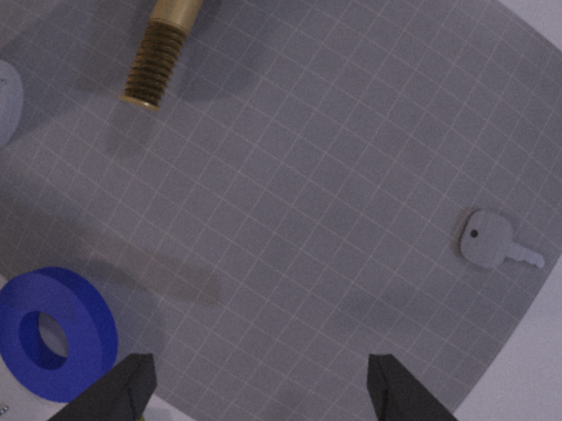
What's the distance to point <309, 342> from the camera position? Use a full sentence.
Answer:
Seen from the camera, point <309, 342> lies at a depth of 192 millimeters.
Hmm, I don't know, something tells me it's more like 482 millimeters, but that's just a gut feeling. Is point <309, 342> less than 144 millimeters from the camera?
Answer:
nope
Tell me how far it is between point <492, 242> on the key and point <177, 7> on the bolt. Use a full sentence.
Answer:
As the crow flies, point <492, 242> on the key to point <177, 7> on the bolt is 176 millimeters.
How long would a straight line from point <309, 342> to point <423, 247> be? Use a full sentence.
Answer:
The segment joining point <309, 342> and point <423, 247> has a length of 70 millimeters.
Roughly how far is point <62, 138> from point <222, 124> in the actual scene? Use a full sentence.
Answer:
Measured in 3D, the distance from point <62, 138> to point <222, 124> is 86 millimeters.
